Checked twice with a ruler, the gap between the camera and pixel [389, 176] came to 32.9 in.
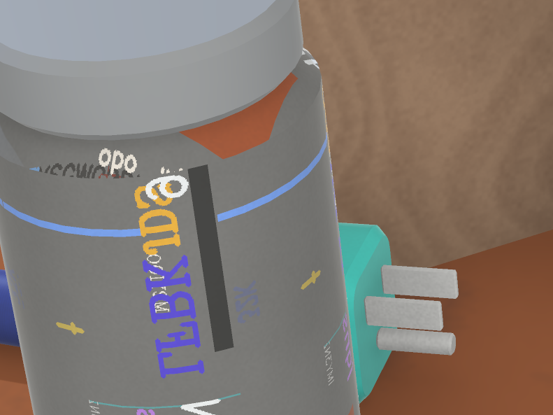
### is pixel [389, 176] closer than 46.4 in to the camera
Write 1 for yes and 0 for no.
1

